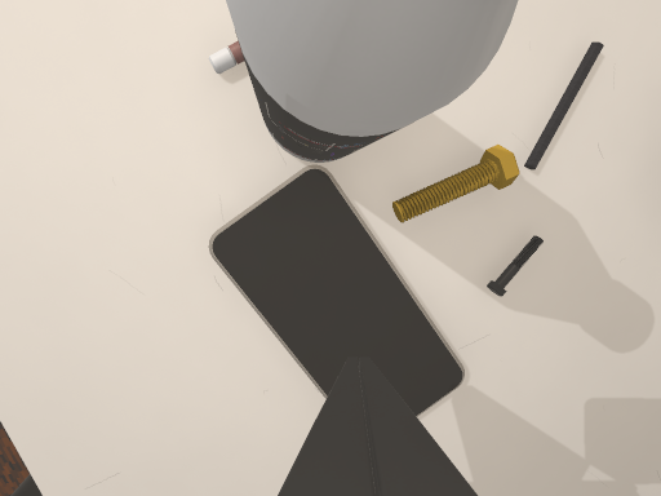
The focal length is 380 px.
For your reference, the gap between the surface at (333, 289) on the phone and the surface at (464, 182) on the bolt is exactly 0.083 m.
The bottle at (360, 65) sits 0.058 m from the camera.
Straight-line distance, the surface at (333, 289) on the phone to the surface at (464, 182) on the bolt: 0.083 m.
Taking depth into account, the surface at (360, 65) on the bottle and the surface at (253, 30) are 0.02 m apart.
